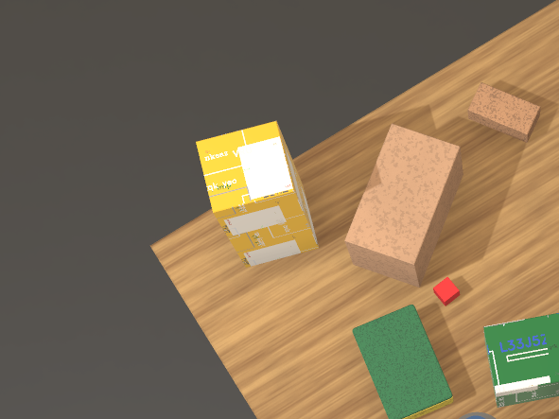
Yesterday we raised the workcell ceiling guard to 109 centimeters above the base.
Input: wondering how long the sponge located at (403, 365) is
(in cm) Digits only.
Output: 11
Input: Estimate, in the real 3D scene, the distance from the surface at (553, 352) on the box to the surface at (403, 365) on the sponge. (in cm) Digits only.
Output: 15
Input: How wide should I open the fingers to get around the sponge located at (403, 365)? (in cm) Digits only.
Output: 7
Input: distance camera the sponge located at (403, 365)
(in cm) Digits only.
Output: 162
